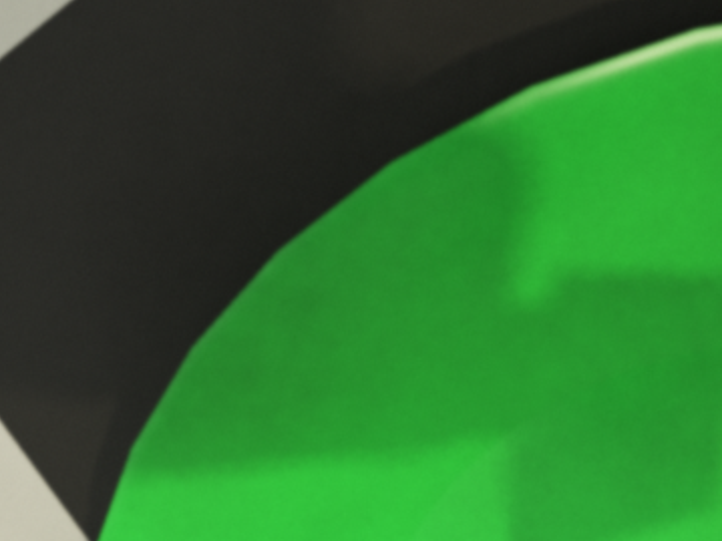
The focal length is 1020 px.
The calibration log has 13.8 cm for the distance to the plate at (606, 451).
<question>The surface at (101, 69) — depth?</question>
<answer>About 13.3 cm</answer>
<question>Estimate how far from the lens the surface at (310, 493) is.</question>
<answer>About 13.5 cm</answer>
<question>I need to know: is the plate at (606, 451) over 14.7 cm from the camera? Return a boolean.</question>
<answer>False</answer>
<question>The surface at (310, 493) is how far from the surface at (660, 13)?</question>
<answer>About 7.2 cm</answer>
